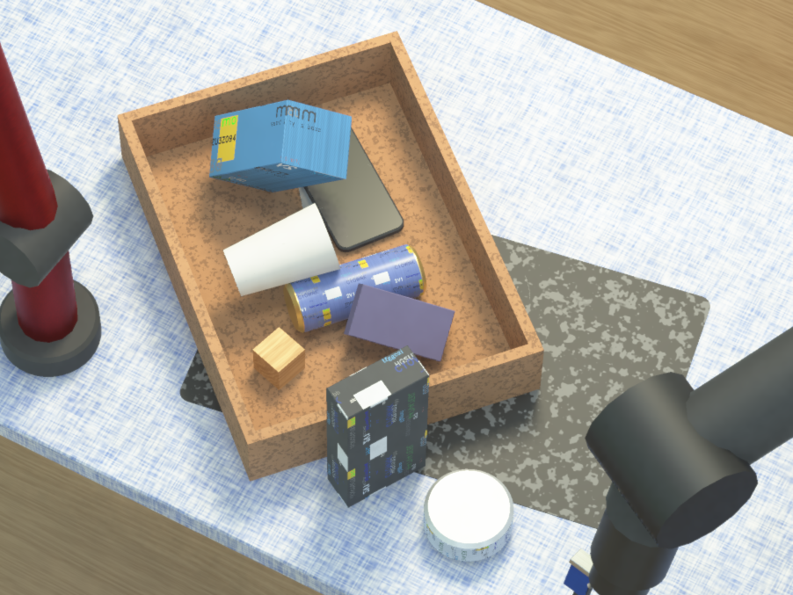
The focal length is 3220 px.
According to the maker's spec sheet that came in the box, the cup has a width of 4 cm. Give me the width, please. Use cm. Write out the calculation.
Physical size: about 4.0 cm (as stated)
There's nothing to calculate: the width is 4.0 cm.
